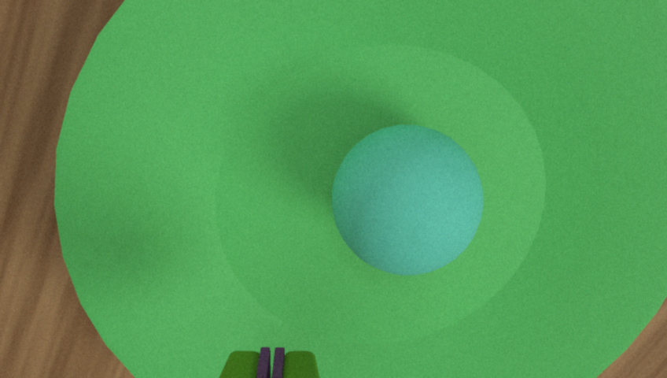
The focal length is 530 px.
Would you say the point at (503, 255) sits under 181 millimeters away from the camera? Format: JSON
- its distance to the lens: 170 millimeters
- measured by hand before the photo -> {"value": true}
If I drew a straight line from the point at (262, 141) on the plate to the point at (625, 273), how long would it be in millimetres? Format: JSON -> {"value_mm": 118}
